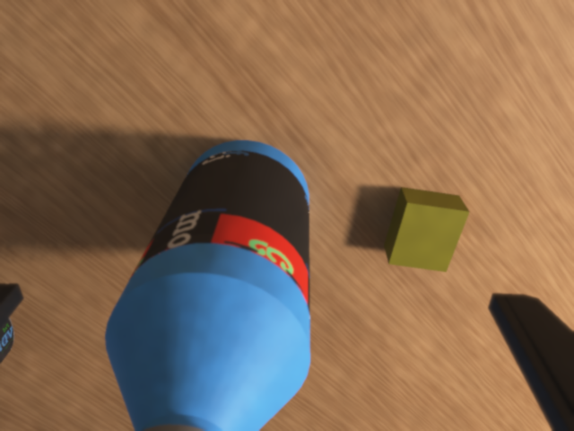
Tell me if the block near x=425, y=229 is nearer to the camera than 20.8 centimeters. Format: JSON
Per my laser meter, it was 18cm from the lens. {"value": true}
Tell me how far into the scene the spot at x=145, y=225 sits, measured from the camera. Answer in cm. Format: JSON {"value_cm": 20.1}
